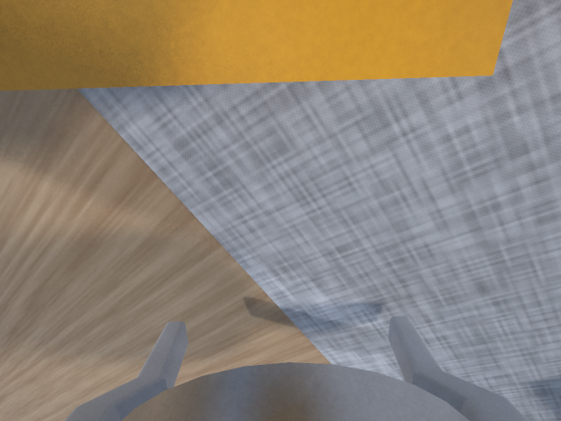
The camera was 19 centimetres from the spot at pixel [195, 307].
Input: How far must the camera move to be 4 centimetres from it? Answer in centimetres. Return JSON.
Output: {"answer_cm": 15}
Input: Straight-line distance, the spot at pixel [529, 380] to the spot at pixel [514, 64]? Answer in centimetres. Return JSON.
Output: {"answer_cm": 16.1}
